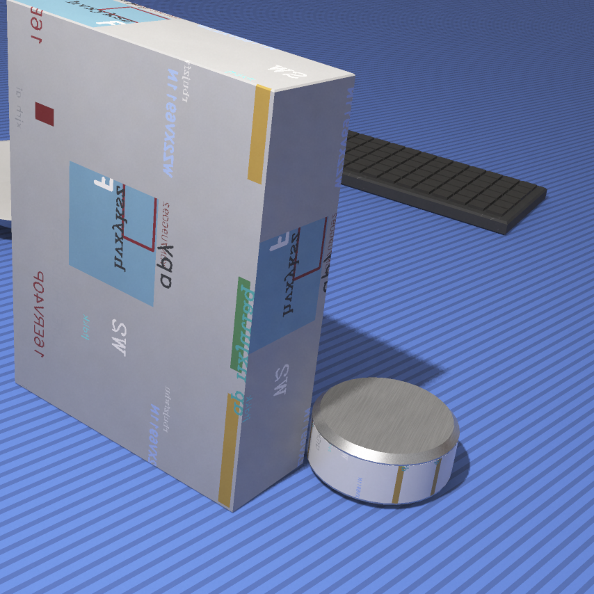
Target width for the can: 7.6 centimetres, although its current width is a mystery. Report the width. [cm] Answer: ~8.2 centimetres
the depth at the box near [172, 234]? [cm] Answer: ~47.7 centimetres
